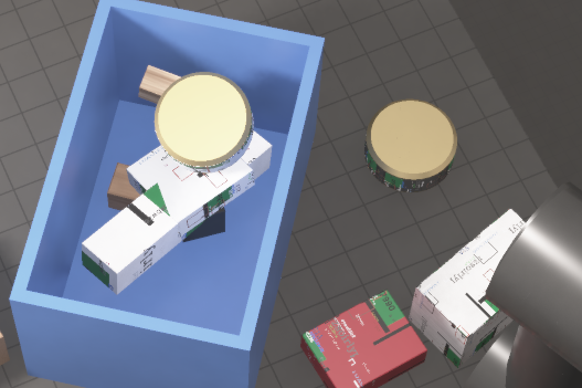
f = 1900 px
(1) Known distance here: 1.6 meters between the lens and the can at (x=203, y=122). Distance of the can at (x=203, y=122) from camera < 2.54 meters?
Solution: yes
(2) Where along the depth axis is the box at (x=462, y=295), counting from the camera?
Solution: 1.61 meters
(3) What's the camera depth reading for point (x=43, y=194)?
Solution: 1.53 meters
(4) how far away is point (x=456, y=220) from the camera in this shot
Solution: 1.72 meters
